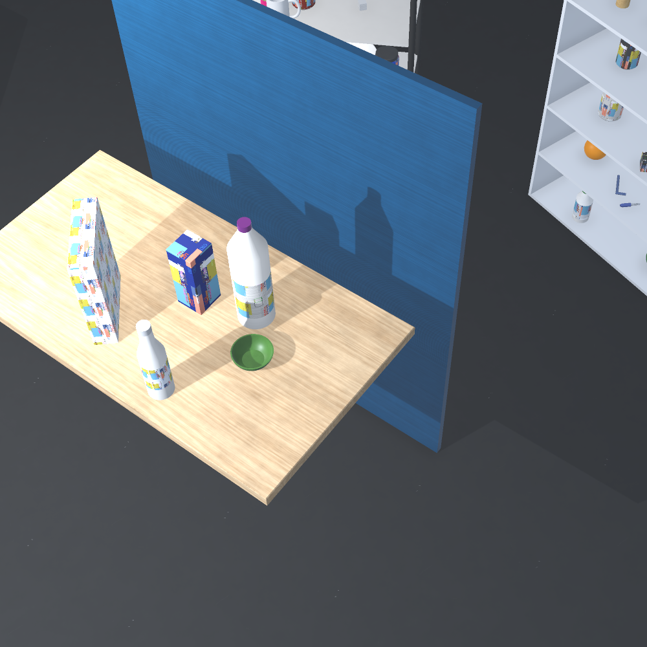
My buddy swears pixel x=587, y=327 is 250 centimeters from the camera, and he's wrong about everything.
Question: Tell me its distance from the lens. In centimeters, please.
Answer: 327

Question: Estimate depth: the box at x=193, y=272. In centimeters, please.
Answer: 223

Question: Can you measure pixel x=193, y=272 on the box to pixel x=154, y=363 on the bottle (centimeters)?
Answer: 24

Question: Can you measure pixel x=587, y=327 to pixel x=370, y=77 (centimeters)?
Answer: 150

